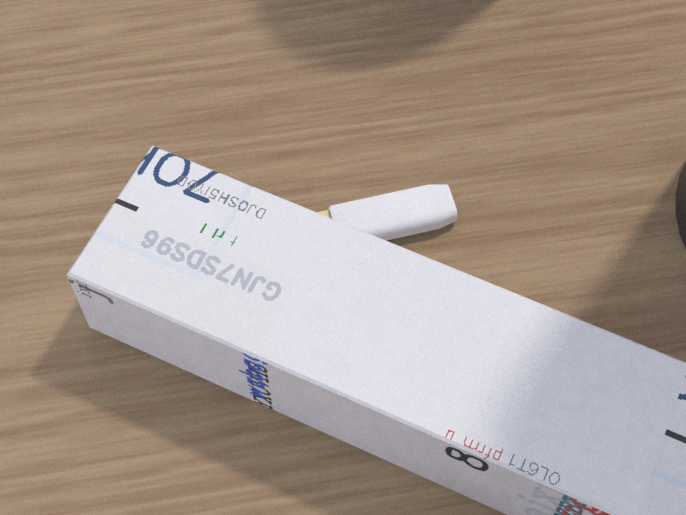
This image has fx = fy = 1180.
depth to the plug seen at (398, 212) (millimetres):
369
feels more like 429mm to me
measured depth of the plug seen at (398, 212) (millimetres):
369
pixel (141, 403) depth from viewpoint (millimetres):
347
